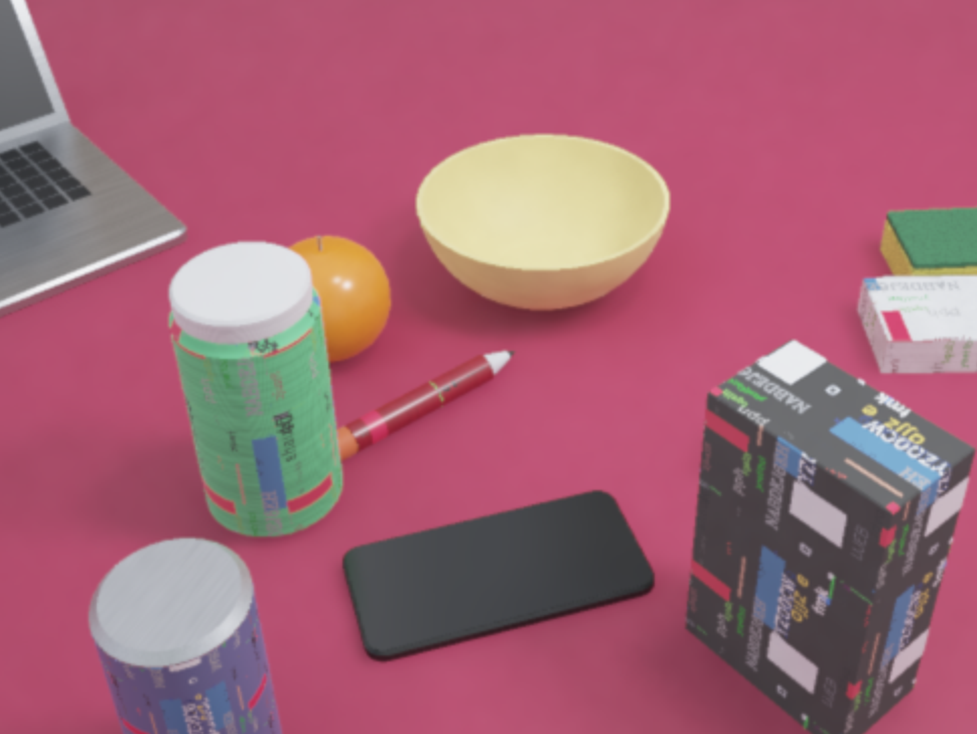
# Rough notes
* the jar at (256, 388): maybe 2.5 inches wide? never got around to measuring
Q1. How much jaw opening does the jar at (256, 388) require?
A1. About 2.9 inches.

